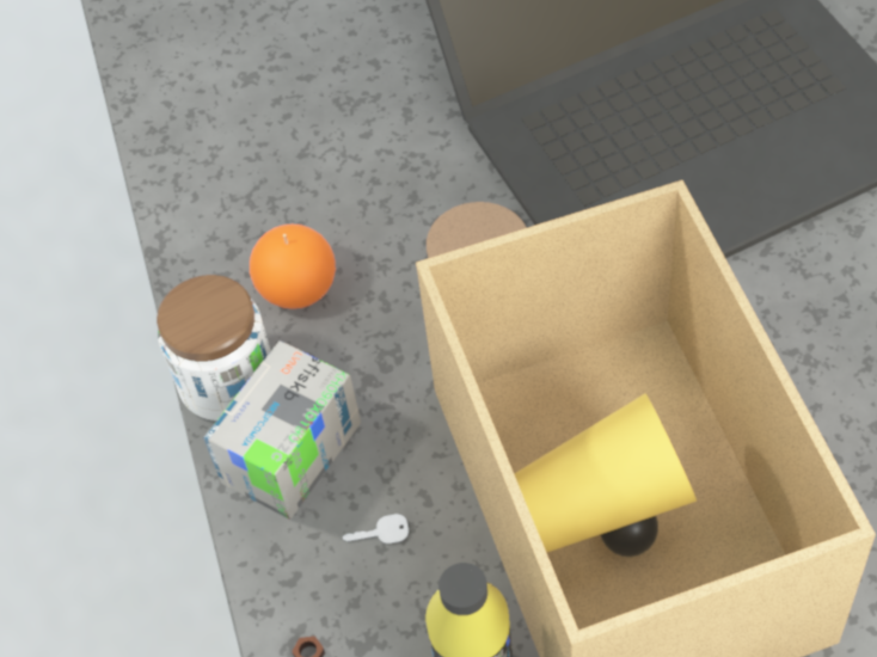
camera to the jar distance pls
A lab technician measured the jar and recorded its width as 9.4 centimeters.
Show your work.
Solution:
Physical span ≈ 9.4 cm (given)
Endpoints: (167, 363), (262, 325)
Span in the image = √((262 − 167)² + (363 − 325)²) = 102 px
Focal length ≈ 1600 px
Depth = focal length × physical span ÷ span in the image = 1600 × 9.4 ÷ 102 = 147.5 cm
